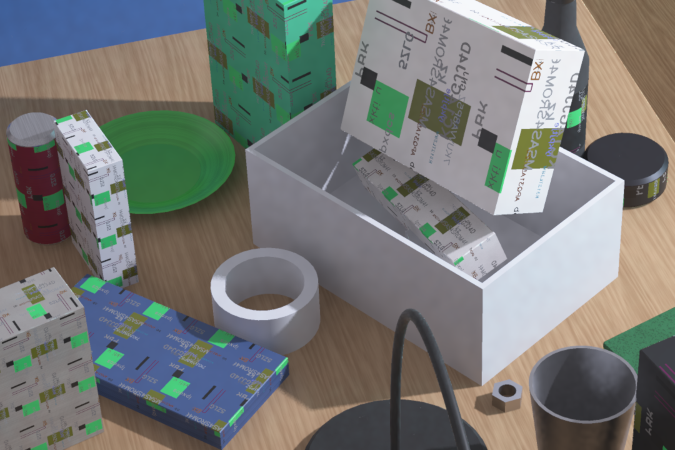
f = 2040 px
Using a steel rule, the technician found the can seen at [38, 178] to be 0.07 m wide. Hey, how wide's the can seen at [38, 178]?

0.07 m

